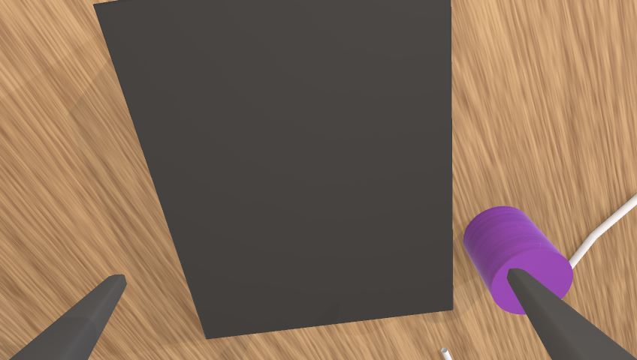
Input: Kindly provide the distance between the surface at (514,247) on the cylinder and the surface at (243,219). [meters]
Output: 0.135 m.
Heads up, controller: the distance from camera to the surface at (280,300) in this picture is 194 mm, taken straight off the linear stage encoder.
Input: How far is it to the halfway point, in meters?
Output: 0.097 m.
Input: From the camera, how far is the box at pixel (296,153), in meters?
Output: 0.164 m.
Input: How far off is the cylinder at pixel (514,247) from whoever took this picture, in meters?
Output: 0.214 m.
